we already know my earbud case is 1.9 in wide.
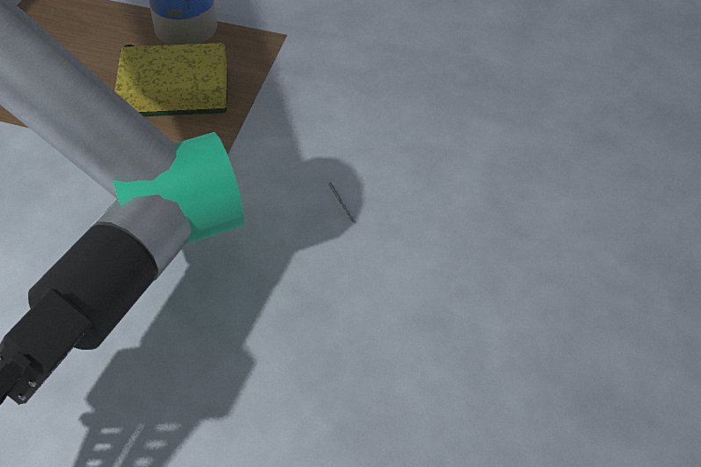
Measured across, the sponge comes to 3 in.
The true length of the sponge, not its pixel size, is 5 in.
